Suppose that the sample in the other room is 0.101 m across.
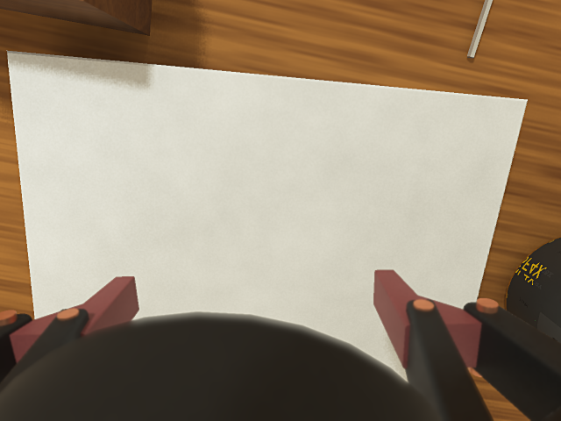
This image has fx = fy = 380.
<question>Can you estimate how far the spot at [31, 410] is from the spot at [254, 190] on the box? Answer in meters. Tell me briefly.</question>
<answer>Around 0.125 m, point to point.</answer>
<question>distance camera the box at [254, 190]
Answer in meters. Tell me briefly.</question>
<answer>That's 0.153 m.</answer>
